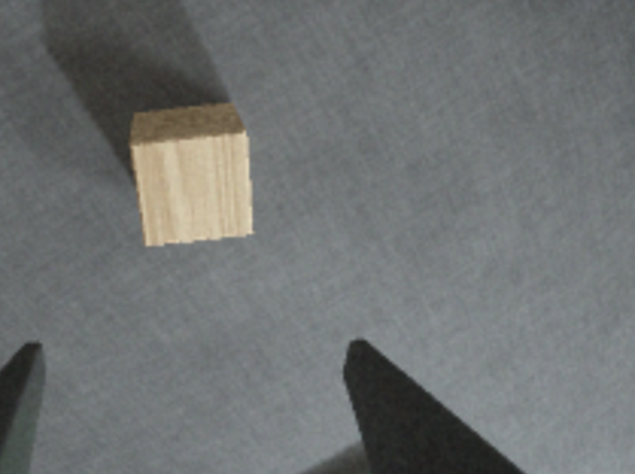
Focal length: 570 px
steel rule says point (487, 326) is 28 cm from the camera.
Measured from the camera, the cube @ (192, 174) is 16.9 cm away.
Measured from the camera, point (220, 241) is 22.1 cm away.
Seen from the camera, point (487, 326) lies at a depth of 28 cm.
